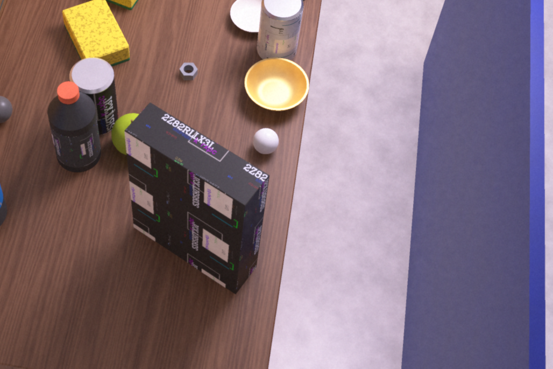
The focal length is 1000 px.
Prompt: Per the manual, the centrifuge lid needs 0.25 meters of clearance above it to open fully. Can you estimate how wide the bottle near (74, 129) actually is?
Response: 0.07 meters

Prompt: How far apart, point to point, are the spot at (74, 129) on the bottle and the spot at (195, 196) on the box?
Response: 0.25 meters

